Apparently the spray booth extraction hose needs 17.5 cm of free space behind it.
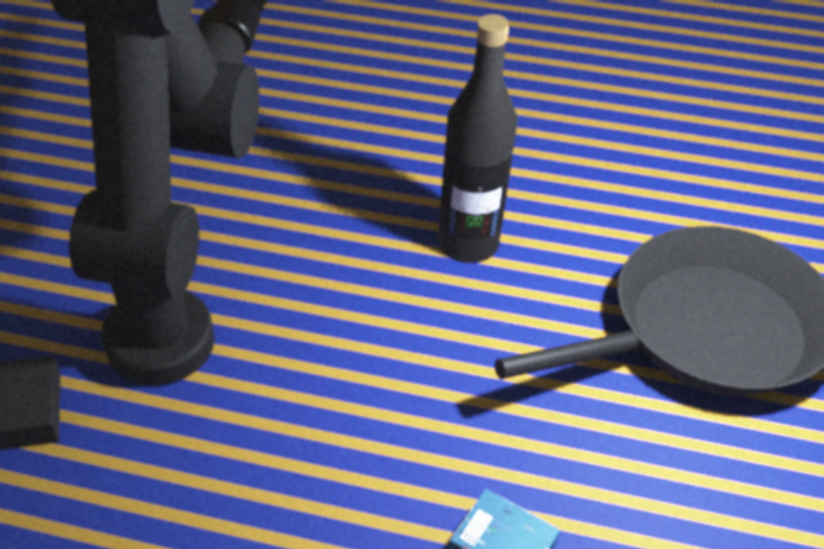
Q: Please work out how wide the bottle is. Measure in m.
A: 0.072 metres or so.
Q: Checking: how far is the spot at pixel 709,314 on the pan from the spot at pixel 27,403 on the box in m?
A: About 0.755 metres, straight-line.
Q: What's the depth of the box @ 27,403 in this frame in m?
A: Maybe 1.028 metres.
